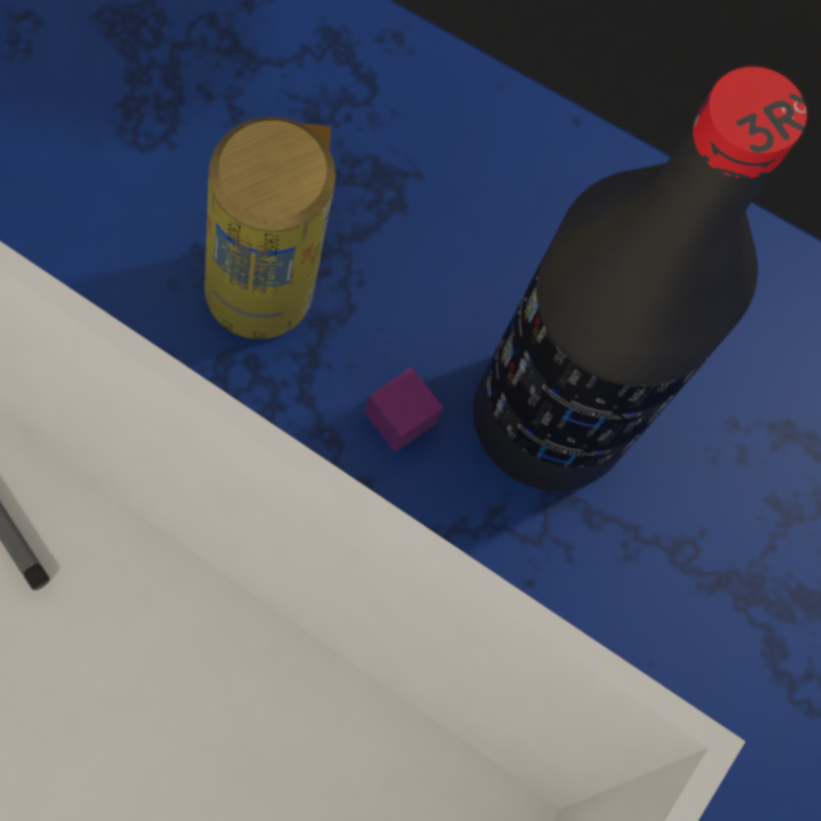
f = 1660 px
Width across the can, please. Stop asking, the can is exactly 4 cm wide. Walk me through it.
Real size = 4.0 cm (your figure)
There's nothing to calculate: the width is 4.0 cm.
